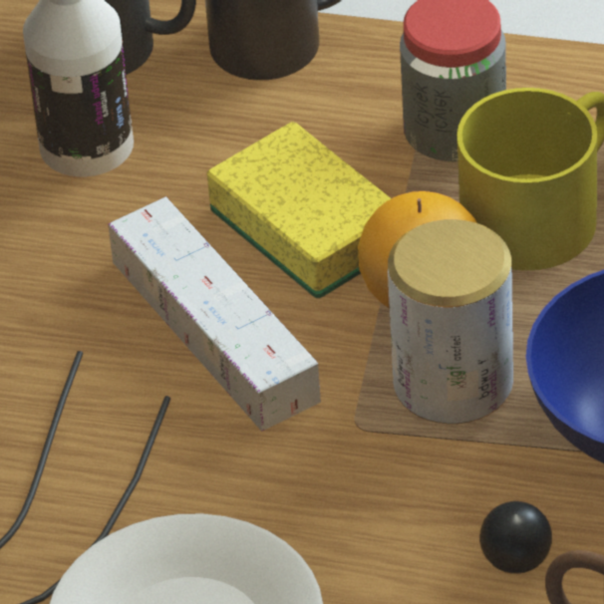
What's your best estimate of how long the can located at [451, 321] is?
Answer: 13 cm.
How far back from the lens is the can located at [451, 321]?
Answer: 219 cm, roughly.
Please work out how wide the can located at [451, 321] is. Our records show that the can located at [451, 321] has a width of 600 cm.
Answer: I think there's been a mix-up: it looks like 7 cm, not 600 cm.
